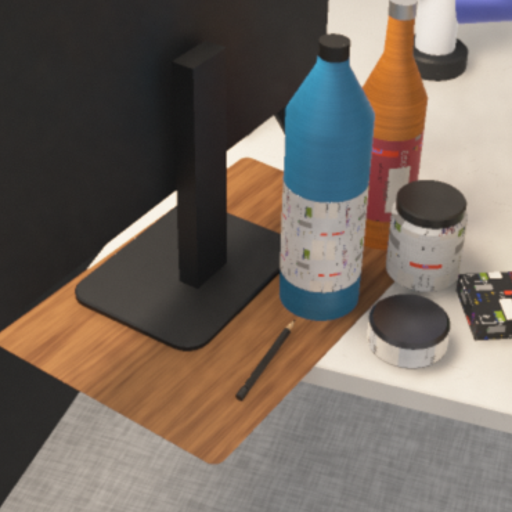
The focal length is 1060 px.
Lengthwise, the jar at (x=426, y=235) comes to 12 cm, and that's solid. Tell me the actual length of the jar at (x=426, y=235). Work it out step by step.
True size ~ 12.0 cm (given)
So the length is 12.0 cm.
